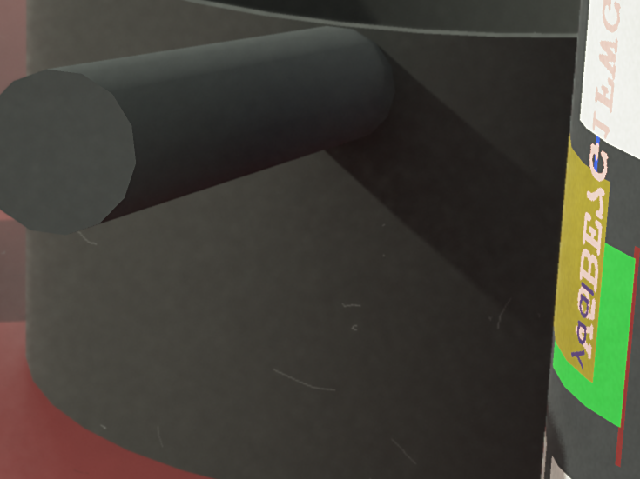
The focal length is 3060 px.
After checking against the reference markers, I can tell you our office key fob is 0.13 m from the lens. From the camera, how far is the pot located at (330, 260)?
approximately 0.576 m
